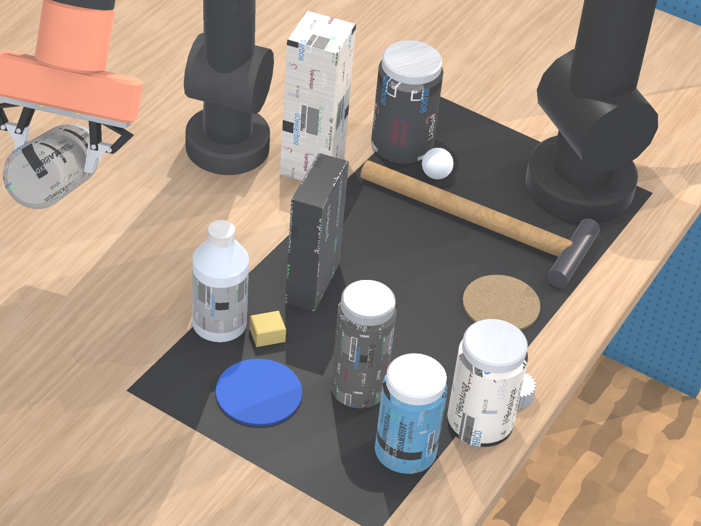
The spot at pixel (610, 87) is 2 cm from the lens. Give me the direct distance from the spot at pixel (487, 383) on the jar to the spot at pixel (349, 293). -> 0.2 metres
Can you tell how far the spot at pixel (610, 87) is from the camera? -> 2 cm can't be right. It looks like about 2 metres.
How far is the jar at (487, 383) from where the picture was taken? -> 1.7 metres
